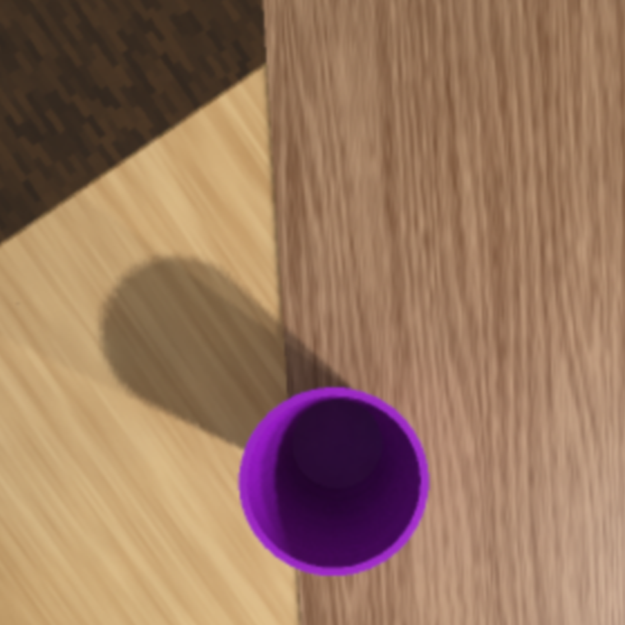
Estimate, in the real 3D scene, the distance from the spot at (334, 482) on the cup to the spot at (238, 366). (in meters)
Roughly 0.072 metres in a straight line.
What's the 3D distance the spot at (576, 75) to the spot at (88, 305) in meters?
Approximately 0.257 metres.
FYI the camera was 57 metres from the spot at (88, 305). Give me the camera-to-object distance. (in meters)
That 57 metres doesn't fit this picture. I'd estimate 0.38 metres.
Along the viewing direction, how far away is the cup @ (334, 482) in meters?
The depth is 0.368 metres.
